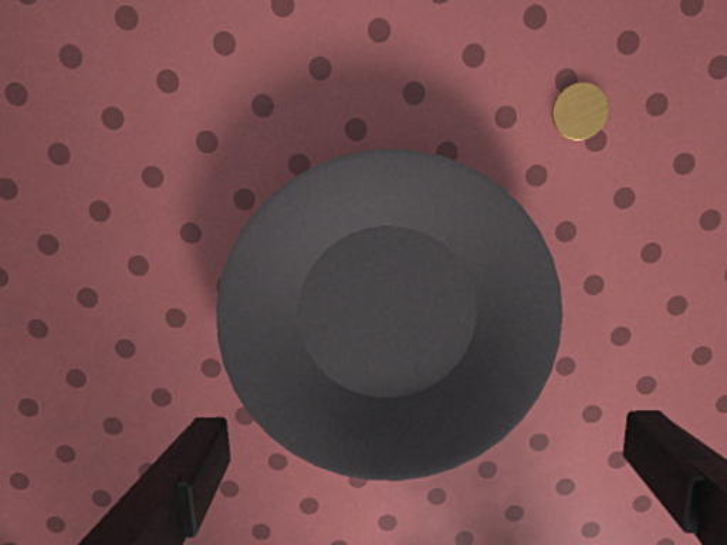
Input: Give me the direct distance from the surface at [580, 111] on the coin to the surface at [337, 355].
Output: 14.6 cm
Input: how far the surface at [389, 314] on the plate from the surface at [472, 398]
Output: 5.2 cm
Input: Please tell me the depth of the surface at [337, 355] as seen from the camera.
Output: 22.6 cm
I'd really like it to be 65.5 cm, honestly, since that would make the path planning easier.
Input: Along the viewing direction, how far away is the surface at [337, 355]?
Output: 22.6 cm
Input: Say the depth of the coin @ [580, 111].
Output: 20.7 cm
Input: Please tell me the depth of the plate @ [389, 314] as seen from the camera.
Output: 22.2 cm
